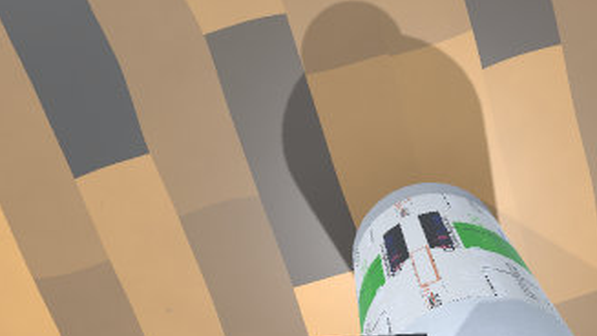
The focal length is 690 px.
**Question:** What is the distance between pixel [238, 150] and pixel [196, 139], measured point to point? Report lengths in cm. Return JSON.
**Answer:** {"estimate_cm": 2}

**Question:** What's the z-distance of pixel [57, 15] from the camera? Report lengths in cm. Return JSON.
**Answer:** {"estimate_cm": 29}

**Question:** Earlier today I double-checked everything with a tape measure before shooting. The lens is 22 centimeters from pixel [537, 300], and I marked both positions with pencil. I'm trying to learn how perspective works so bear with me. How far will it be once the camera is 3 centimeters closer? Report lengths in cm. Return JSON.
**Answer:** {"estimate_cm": 19}

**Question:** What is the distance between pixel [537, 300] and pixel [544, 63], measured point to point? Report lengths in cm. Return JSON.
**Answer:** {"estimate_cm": 13}

